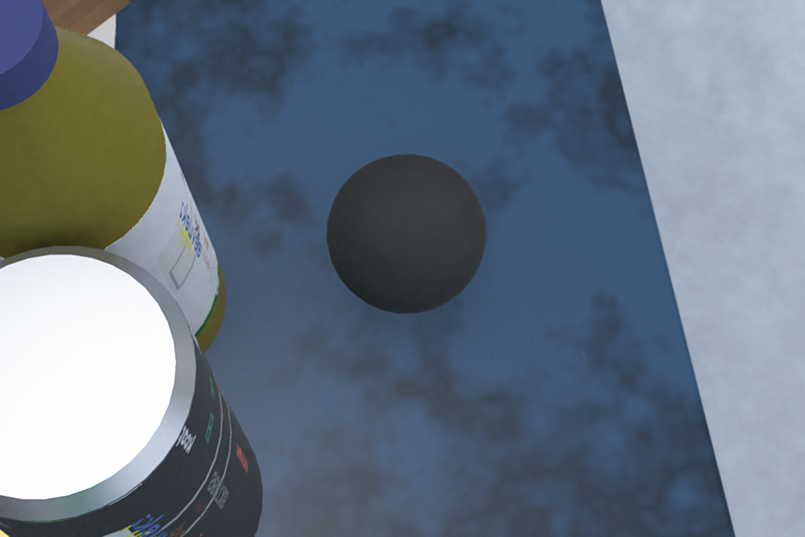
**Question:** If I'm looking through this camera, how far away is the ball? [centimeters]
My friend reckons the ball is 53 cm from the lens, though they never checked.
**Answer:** Close to 43.4 cm.

